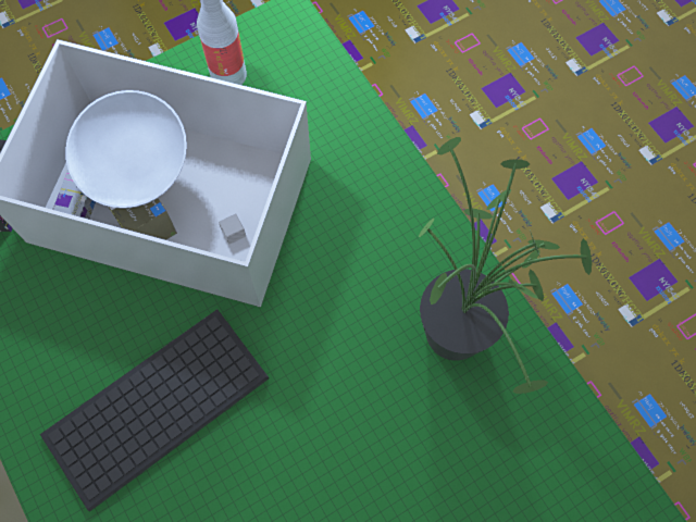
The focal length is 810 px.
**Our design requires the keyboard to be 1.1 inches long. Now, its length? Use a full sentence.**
The overall length of the keyboard works out to 11.8 inches.

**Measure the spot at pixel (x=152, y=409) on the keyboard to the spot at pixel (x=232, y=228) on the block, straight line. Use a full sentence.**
The direct distance between the spot at pixel (x=152, y=409) on the keyboard and the spot at pixel (x=232, y=228) on the block works out to 11.4 inches.

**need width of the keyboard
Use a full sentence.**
The true width of the keyboard is 5.1 inches.

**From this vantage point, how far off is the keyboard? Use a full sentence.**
The range from the camera to the keyboard is 45.1 inches.

